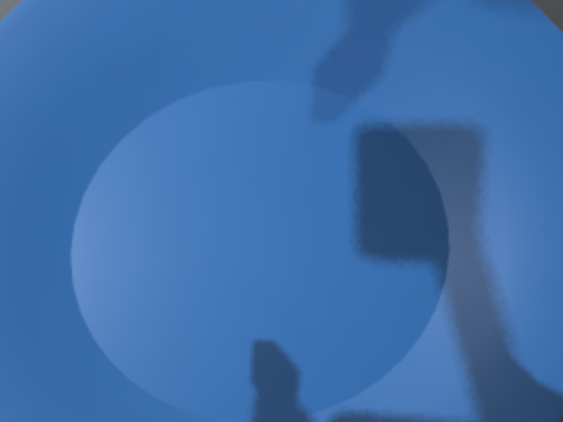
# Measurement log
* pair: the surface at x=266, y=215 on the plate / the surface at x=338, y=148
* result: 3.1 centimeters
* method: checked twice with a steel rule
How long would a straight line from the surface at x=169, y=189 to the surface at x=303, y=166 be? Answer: about 4.2 centimeters
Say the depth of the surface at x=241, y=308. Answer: about 21.3 centimeters
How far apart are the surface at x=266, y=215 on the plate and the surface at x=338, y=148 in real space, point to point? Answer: 3.1 centimeters
